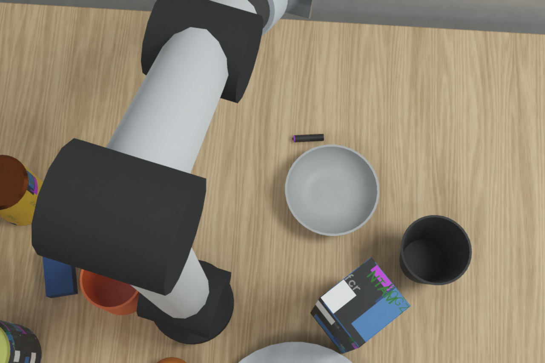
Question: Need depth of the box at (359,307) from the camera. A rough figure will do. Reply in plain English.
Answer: The box at (359,307) has a depth from the camera of 86 centimetres.

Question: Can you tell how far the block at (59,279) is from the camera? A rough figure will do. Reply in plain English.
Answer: The block at (59,279) is at a depth of 104 centimetres.

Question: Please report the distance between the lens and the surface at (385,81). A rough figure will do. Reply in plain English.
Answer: The depth of the surface at (385,81) is 114 centimetres.

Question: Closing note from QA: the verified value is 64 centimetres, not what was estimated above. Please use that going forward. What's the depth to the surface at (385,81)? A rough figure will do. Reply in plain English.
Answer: The camera is separated from the surface at (385,81) by 64 centimetres.

